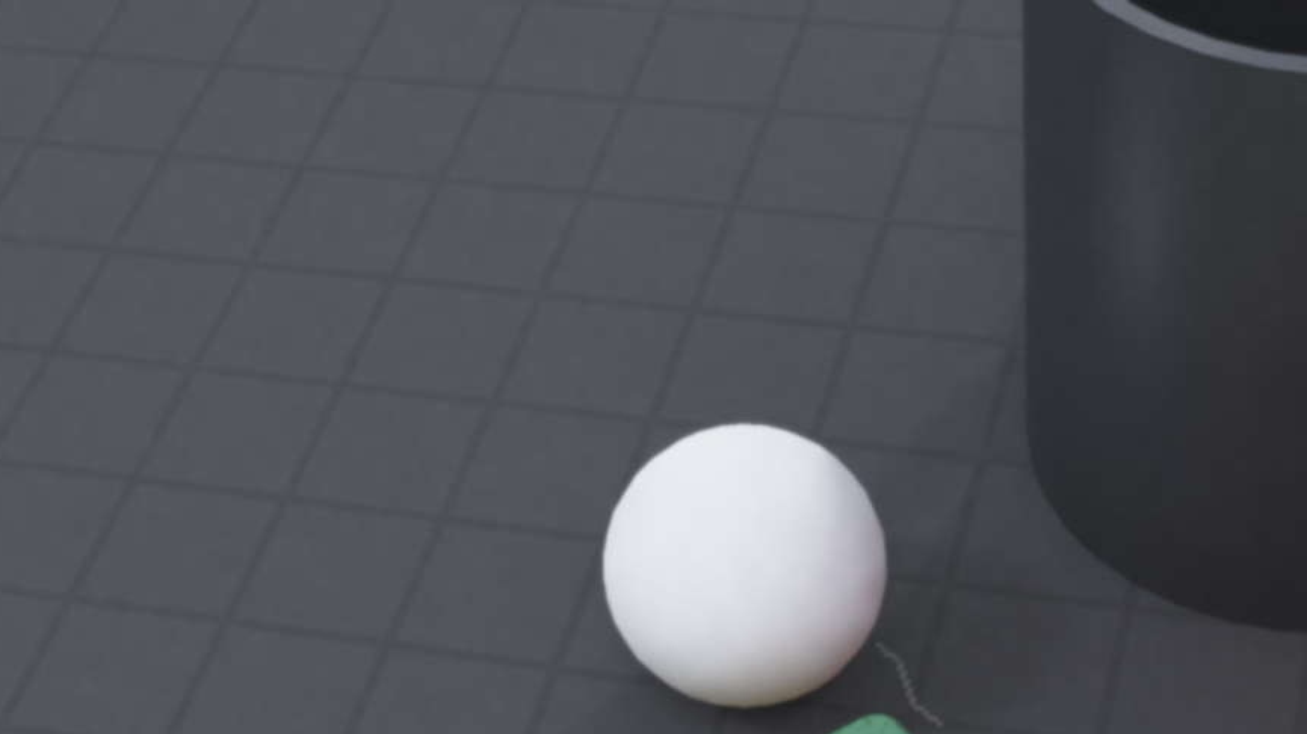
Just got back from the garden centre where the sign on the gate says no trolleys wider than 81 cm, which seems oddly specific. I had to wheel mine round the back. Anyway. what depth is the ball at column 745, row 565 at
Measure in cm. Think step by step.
Actual size ≈ 3.9 cm
Edges: (645, 467), (843, 665)
Size in the image = √((843 − 645)² + (665 − 467)²) = 280 px
Focal length ≈ 2880 px
Distance = focal length × actual size ÷ size in the image = 2880 × 3.9 ÷ 280 = 40.1 cm
